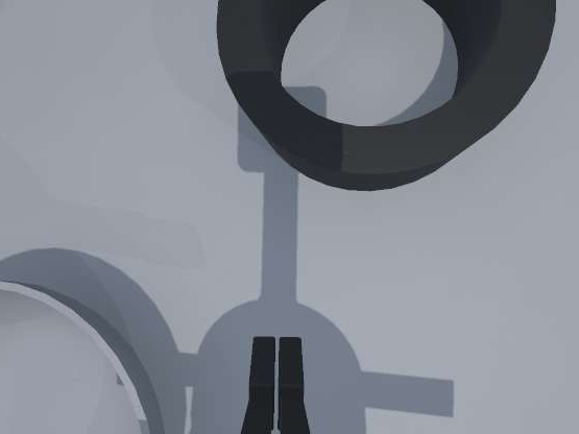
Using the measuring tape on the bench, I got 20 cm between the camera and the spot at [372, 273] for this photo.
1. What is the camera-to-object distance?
The depth is 20 cm.
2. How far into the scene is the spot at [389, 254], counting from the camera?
That's 19.9 cm.
